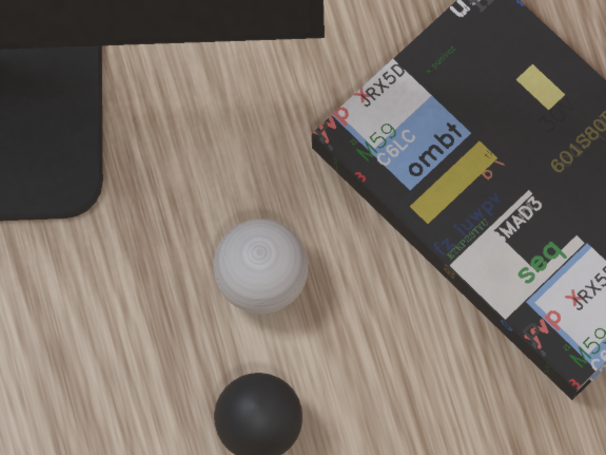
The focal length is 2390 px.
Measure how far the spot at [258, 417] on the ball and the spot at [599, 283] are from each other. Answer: It's about 0.8 ft.
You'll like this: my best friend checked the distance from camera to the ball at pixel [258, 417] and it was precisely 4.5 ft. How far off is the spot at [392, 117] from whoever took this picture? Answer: The depth is 4.8 ft.
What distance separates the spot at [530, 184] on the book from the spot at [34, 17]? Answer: Straight line: 1 ft.
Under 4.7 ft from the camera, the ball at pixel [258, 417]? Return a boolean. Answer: true
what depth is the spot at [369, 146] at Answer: 4.7 ft from the camera.
